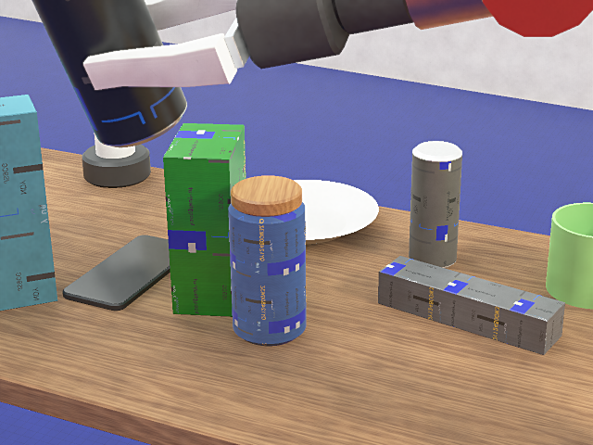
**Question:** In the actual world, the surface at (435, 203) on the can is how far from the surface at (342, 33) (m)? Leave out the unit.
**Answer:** 0.54

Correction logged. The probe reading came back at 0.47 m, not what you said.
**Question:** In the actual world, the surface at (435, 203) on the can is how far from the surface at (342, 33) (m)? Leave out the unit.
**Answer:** 0.47

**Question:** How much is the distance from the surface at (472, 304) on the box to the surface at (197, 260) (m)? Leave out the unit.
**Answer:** 0.238

